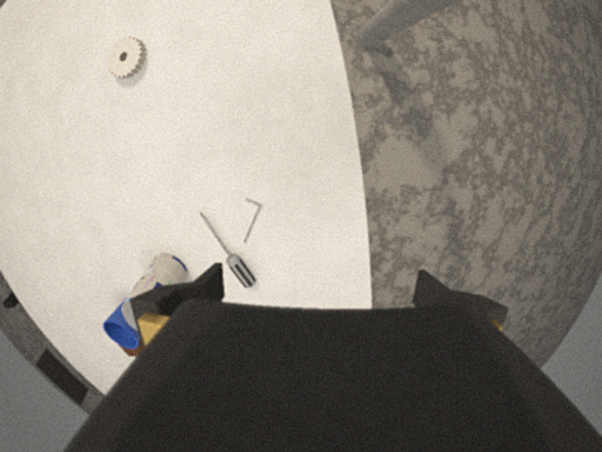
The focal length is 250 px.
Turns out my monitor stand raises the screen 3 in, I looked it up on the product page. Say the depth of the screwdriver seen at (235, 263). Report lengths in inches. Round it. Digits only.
14
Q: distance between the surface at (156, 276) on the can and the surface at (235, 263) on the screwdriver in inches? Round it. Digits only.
5
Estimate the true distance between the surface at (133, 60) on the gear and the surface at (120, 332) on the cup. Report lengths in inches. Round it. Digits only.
18
